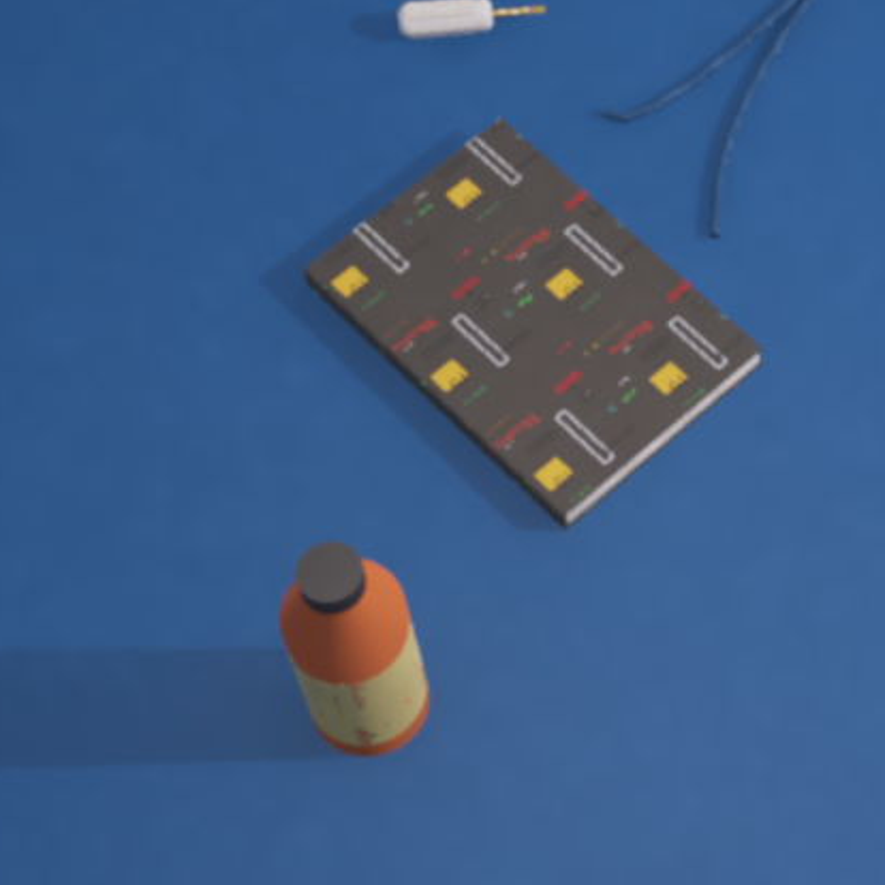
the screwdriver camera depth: 146 cm
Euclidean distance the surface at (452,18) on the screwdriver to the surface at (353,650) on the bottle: 44 cm
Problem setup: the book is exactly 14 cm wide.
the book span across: 14 cm
